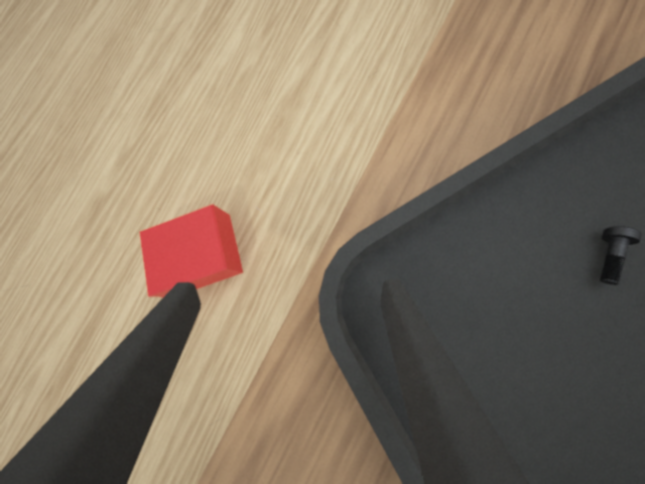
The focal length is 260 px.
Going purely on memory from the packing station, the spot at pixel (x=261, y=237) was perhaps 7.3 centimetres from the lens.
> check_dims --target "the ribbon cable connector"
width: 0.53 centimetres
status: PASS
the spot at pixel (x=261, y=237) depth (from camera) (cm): 15.4
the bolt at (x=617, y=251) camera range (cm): 11.3
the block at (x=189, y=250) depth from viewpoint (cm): 13.6
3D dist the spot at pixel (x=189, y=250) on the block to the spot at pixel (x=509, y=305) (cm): 15.7
